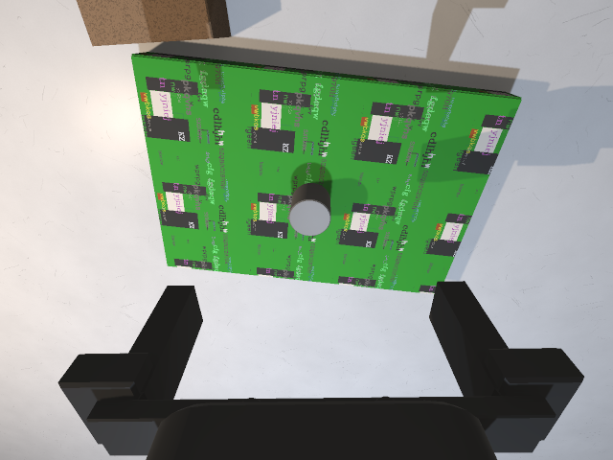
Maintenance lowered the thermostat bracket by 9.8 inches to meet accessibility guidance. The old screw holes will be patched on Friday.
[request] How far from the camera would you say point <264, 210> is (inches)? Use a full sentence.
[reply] The camera is separated from point <264, 210> by 9.6 inches.
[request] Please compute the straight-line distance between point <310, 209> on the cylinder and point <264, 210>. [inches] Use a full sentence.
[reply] Going straight from point <310, 209> on the cylinder to point <264, 210> covers 1.9 inches.
